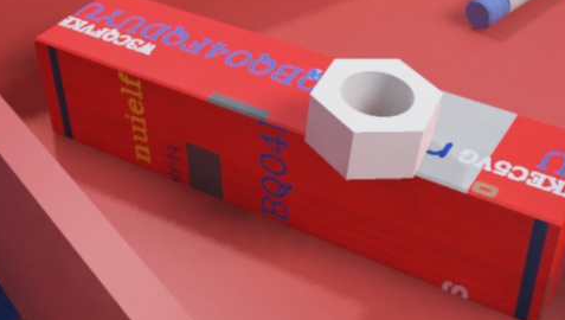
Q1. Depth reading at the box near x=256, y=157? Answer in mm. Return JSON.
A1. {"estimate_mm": 275}

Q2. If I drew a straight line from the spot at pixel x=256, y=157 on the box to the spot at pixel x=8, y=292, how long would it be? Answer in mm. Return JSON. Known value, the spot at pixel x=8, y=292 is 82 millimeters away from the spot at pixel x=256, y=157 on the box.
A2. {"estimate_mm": 82}

